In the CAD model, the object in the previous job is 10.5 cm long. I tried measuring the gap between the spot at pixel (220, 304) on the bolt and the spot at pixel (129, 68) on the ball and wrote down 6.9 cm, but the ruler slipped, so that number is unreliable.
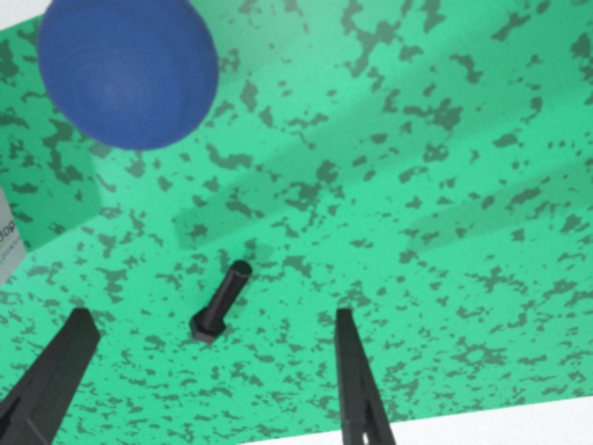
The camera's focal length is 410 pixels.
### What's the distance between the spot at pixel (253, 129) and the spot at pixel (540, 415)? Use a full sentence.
Taking depth into account, the spot at pixel (253, 129) and the spot at pixel (540, 415) are 20.3 cm apart.

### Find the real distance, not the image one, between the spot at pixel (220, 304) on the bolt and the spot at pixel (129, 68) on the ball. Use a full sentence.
The spot at pixel (220, 304) on the bolt and the spot at pixel (129, 68) on the ball are 9.4 cm apart.

